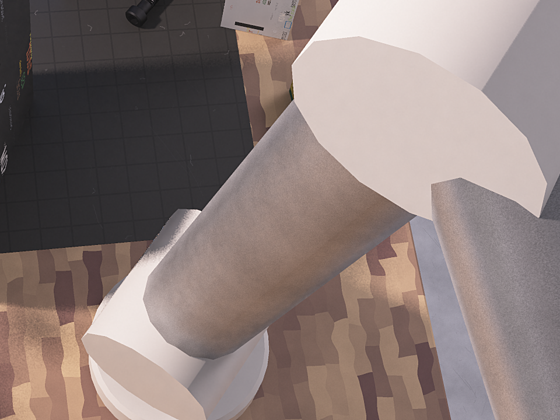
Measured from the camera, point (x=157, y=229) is 112.9 cm away.
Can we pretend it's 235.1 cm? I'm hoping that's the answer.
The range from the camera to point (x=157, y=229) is 112.9 cm.
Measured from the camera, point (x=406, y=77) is 47.3 cm away.
